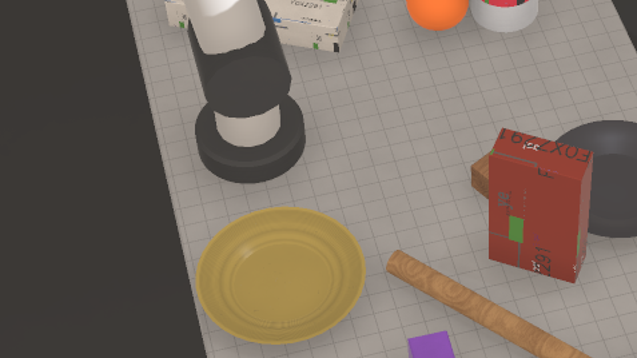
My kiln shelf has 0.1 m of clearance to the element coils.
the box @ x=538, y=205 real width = 0.1 m
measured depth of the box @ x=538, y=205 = 1.71 m
